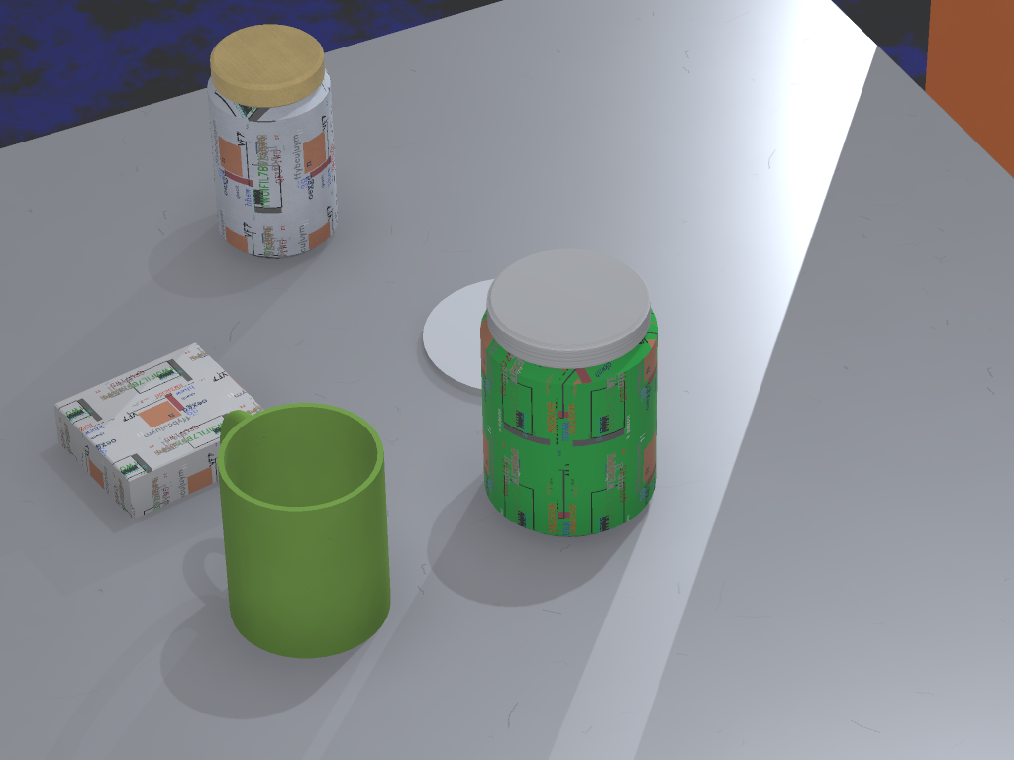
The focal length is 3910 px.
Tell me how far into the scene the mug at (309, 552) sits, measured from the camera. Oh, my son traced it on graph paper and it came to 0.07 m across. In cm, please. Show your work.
Physical size = 7.0 cm, as given
Edge pixels: (224, 535), (386, 525)
Size in the image = √((386 - 224)² + (535 - 525)²) = 162 px
Depth = focal length × physical size / size in the image = 3910 × 7.0 / 162 = 169.0 cm
